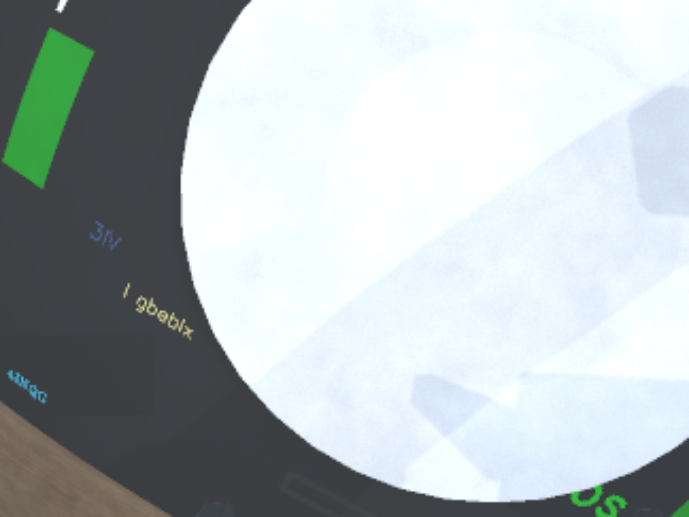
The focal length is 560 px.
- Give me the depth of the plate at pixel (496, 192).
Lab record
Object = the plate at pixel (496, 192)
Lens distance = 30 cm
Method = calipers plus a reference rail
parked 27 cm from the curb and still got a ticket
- 30 cm
